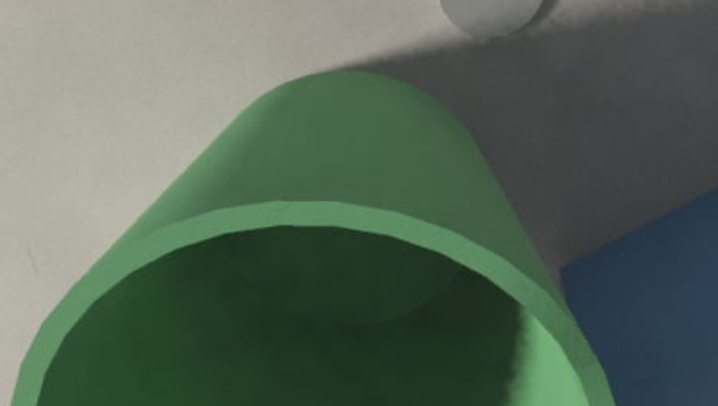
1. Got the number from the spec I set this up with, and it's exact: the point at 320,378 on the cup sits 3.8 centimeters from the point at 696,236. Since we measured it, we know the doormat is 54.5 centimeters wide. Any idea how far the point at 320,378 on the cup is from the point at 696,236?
Straight line: 3.8 centimeters.
